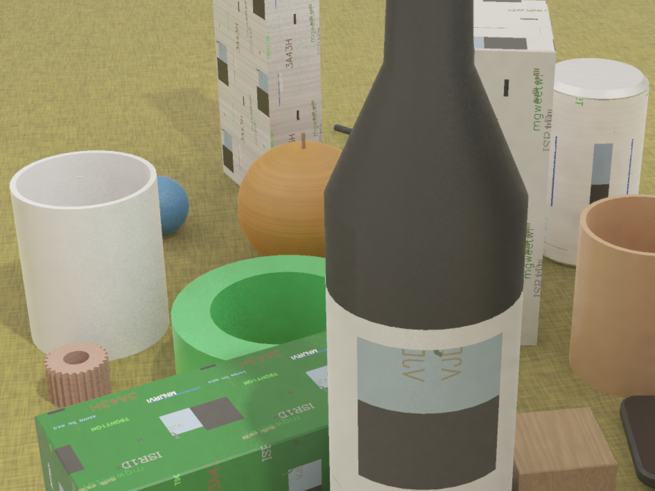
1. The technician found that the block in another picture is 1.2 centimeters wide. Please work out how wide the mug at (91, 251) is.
7.6 centimeters
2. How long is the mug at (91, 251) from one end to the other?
11.3 centimeters
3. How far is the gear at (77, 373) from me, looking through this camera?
65.3 centimeters
